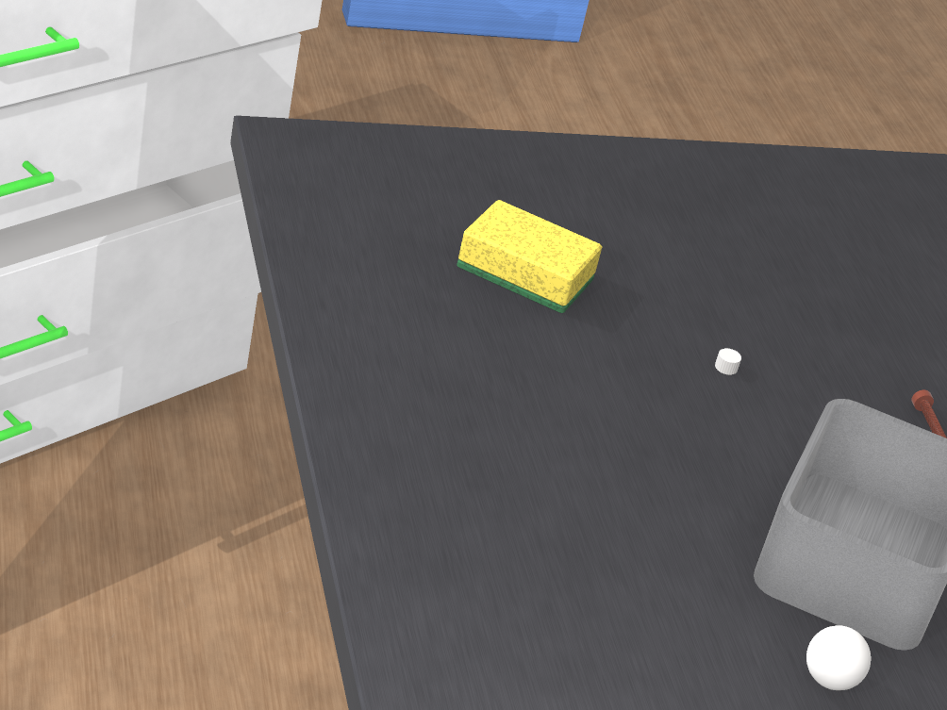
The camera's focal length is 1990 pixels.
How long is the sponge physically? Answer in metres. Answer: 0.1
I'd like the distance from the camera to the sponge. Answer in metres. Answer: 1.49
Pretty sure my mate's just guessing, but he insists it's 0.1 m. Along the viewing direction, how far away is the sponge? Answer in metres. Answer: 1.49
